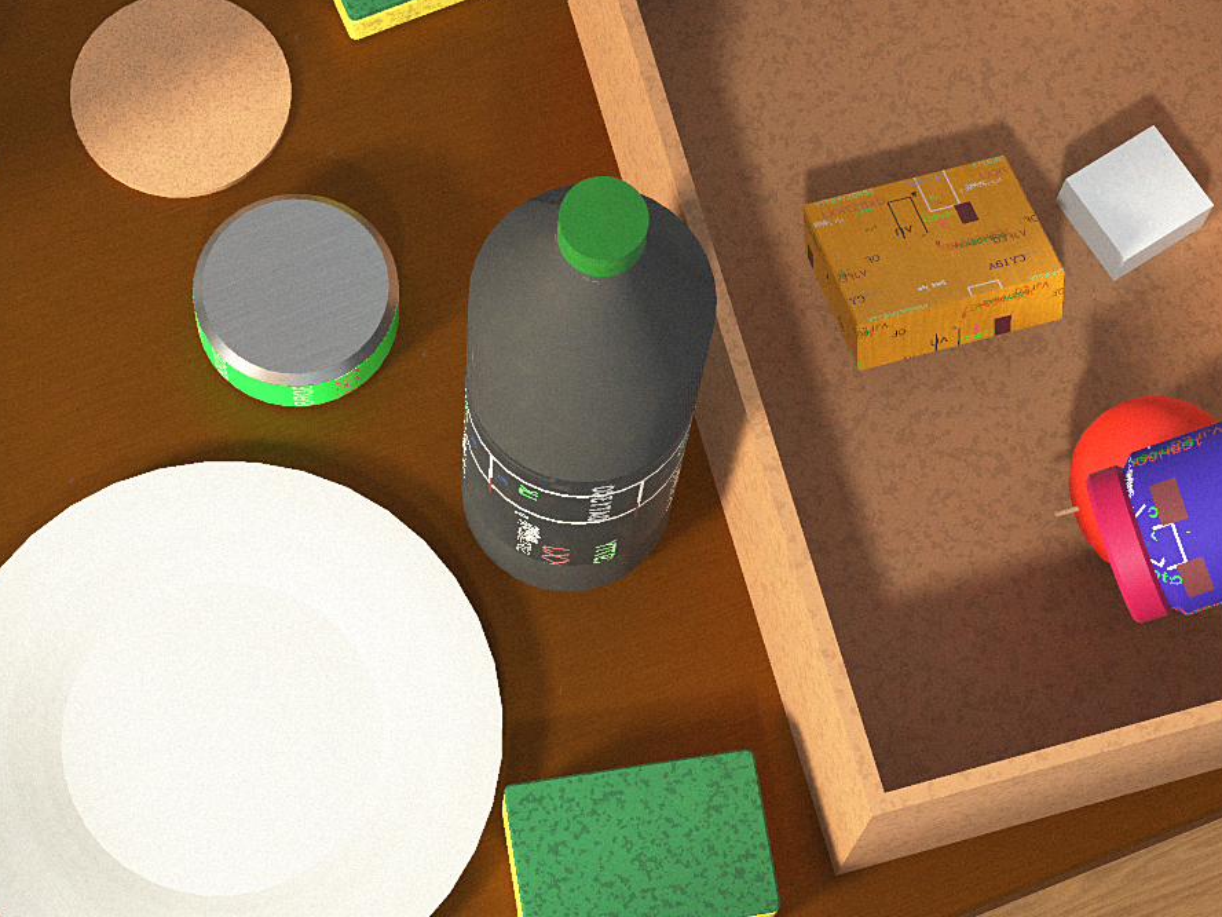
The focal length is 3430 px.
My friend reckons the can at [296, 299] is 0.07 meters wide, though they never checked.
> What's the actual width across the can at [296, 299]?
I'd put it at 0.08 meters.
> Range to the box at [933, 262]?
About 1.42 meters from the camera.
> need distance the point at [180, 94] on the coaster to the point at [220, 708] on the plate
Roughly 0.27 meters.
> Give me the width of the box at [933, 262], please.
Maybe 0.1 meters.
